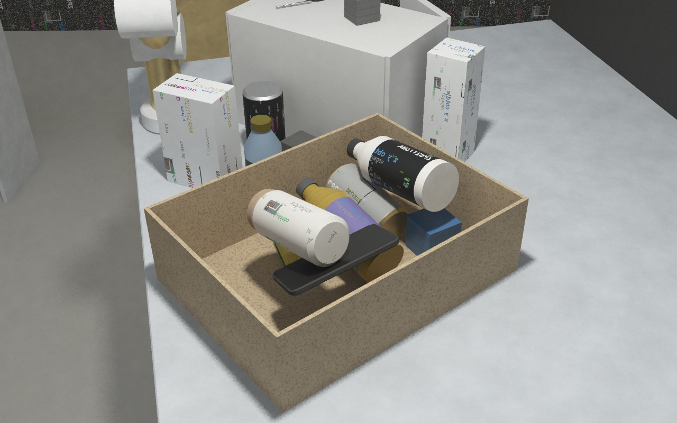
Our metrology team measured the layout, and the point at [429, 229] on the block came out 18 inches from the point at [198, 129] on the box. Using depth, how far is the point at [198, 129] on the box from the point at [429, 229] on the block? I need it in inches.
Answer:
18
